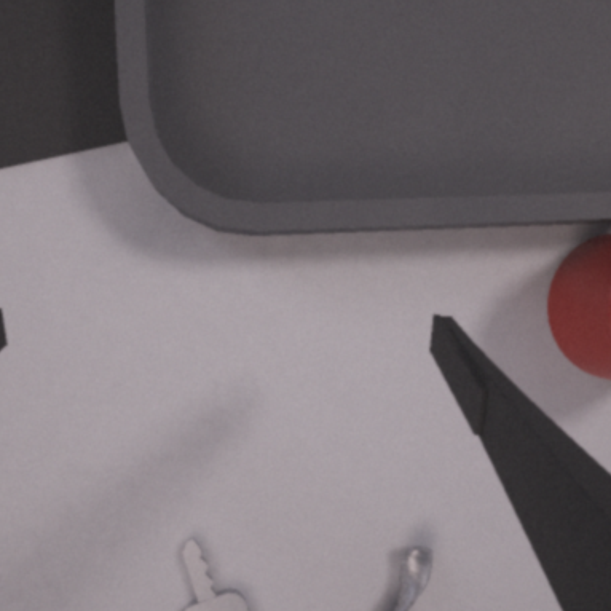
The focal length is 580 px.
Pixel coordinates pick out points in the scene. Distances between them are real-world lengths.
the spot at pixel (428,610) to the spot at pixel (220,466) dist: 82 millimetres
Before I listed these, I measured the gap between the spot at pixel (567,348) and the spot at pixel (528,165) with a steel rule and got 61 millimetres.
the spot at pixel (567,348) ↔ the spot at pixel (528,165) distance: 61 millimetres
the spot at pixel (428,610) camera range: 198 millimetres
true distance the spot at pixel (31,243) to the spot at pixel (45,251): 5 millimetres
